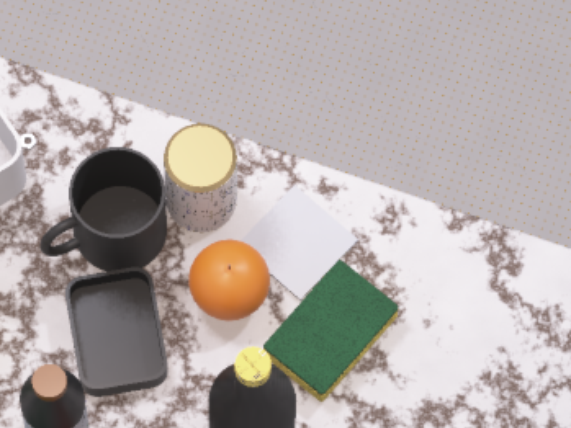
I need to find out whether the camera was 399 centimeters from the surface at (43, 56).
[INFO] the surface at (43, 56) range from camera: 442 centimeters
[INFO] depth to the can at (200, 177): 338 centimeters
